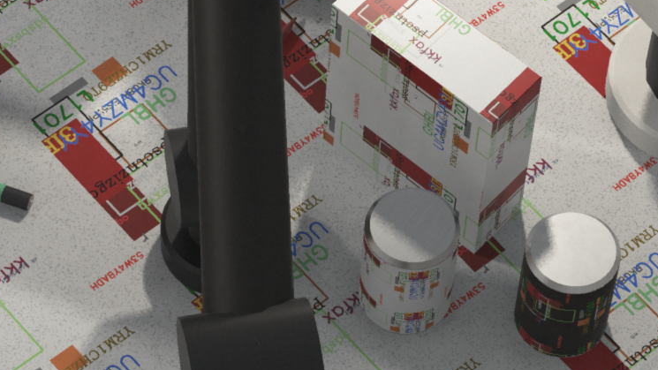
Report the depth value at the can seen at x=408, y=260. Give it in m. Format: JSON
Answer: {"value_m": 2.63}
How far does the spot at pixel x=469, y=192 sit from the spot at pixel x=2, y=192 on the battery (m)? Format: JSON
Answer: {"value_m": 0.38}
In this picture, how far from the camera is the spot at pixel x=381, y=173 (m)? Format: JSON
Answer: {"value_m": 2.78}
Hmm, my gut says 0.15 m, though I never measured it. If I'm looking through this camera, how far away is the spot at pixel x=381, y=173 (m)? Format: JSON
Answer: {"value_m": 2.78}
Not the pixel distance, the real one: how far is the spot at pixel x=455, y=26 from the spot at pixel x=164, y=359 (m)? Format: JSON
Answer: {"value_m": 0.35}
